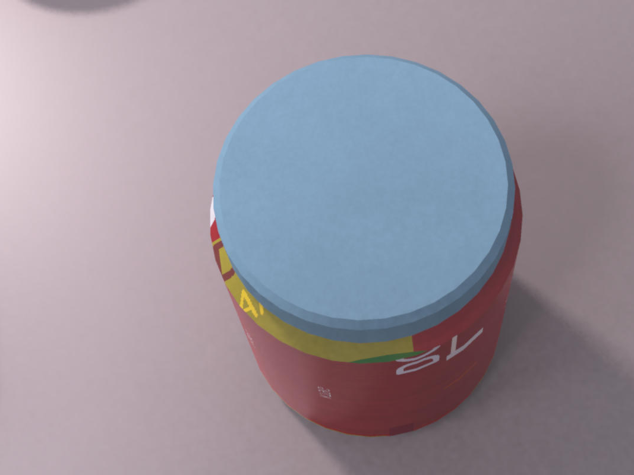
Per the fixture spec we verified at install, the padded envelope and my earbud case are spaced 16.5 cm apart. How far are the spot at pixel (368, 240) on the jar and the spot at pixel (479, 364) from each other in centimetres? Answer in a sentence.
As the crow flies, the spot at pixel (368, 240) on the jar to the spot at pixel (479, 364) is 8.4 centimeters.
